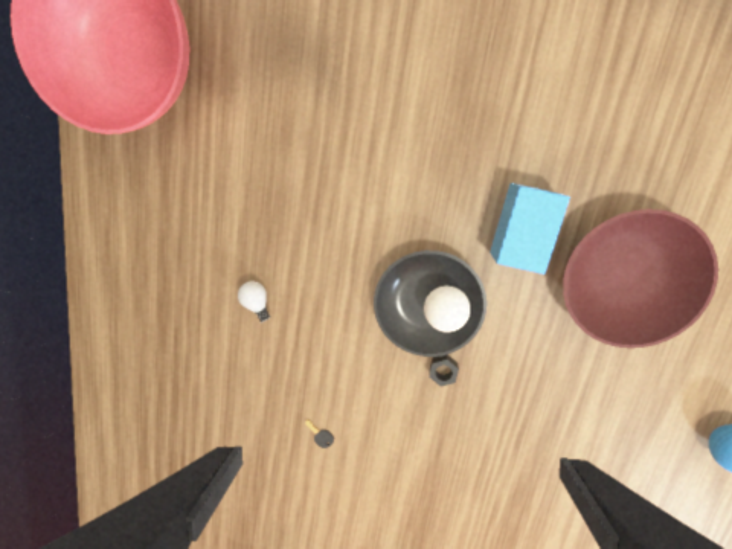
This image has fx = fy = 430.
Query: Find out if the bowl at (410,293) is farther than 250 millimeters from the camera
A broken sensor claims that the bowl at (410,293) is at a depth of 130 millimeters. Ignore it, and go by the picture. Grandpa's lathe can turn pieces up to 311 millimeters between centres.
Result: Yes
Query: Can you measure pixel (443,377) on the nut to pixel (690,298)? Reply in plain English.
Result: Straight line: 220 millimeters.
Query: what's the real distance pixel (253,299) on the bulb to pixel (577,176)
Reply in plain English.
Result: Estimated: 305 millimeters.
